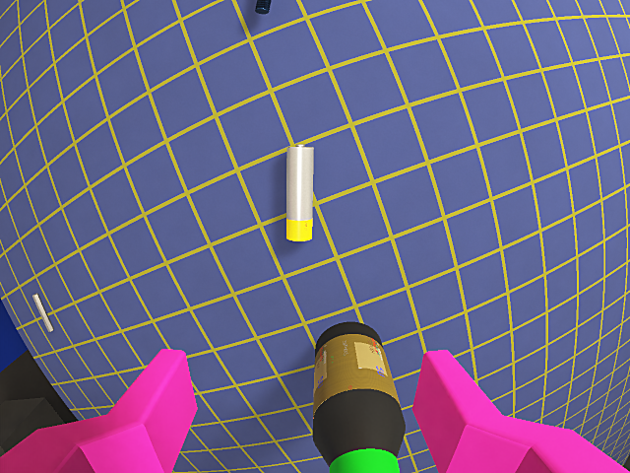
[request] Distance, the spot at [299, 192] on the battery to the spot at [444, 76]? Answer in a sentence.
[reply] The distance from the spot at [299, 192] on the battery to the spot at [444, 76] is 108 mm.
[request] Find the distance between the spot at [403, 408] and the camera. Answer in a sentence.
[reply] Relative to the camera, the spot at [403, 408] sits at a depth of 220 mm.
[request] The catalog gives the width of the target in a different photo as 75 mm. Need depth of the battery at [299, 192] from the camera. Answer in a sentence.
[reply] Along the camera's viewing axis, the battery at [299, 192] is 165 mm out.
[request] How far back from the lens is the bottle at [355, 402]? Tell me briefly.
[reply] The depth of the bottle at [355, 402] is 128 mm.
